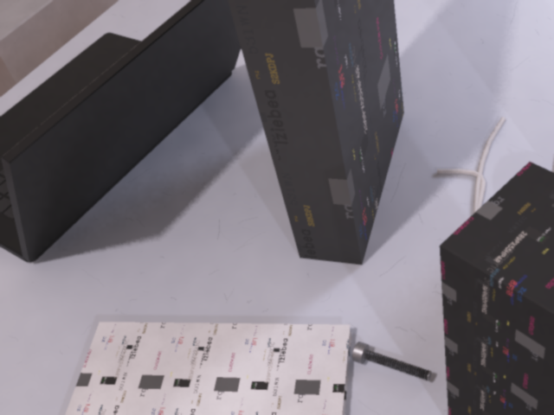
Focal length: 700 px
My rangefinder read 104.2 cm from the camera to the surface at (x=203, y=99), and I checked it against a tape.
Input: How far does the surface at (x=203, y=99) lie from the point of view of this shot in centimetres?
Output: 104.2 cm
